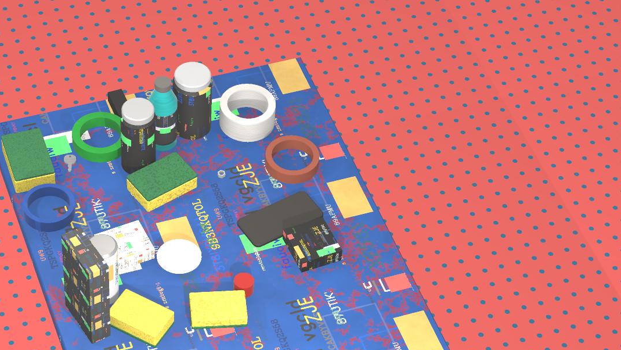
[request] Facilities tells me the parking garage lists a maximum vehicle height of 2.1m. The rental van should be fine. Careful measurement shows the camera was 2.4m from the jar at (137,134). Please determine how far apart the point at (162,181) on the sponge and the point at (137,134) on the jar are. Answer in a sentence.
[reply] The straight-line distance between the point at (162,181) on the sponge and the point at (137,134) on the jar is 0.07m.
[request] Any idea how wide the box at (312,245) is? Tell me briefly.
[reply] The box at (312,245) has a width of 0.06m.
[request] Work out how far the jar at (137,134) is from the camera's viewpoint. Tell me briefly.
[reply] The camera is separated from the jar at (137,134) by 2.4m.
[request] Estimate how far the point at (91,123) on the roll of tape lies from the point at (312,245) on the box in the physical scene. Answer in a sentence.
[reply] Taking depth into account, the point at (312,245) on the box and the point at (91,123) on the roll of tape are 0.36m apart.
